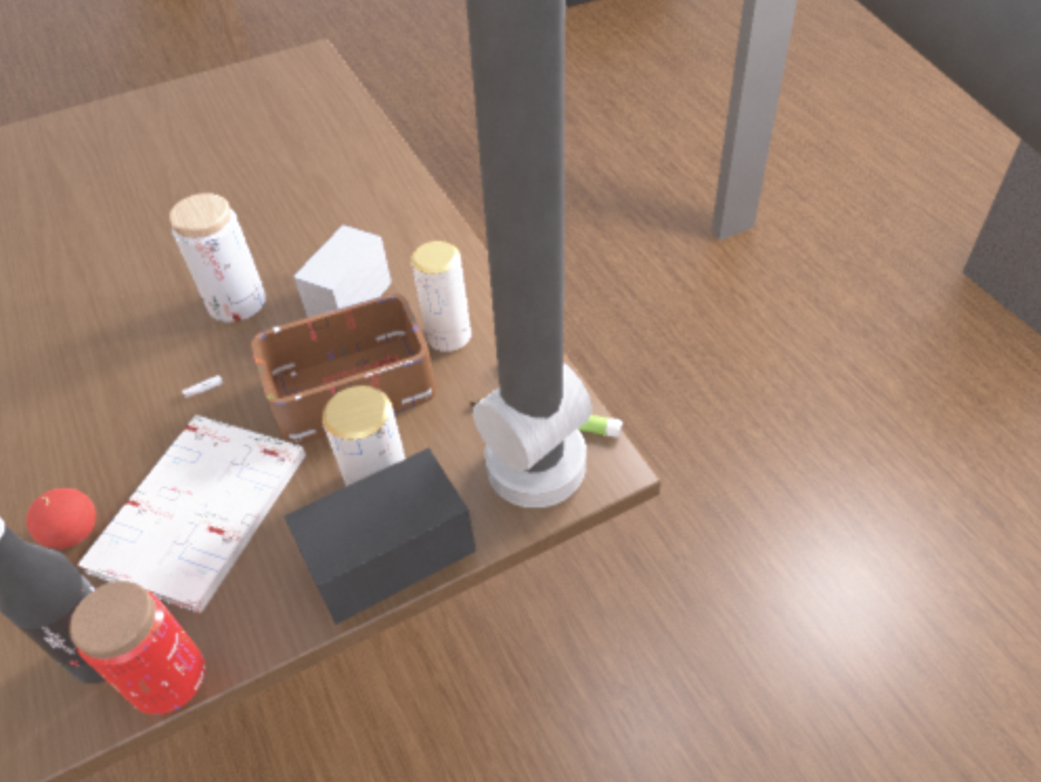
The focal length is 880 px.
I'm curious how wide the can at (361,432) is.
Approximately 6 centimetres.
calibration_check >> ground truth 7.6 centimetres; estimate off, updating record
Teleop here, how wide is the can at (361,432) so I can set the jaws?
7.6 centimetres.
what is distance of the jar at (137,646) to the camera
Approximately 88.5 centimetres.
